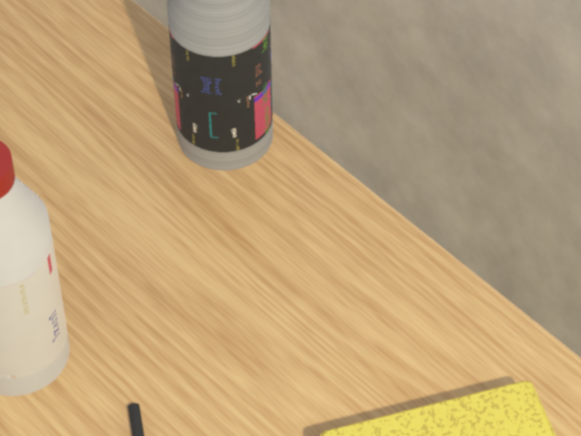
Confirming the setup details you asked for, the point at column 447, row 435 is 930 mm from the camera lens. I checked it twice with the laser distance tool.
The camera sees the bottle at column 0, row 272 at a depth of 917 mm.
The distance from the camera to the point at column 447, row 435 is 930 mm.
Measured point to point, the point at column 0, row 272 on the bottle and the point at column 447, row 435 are 226 mm apart.
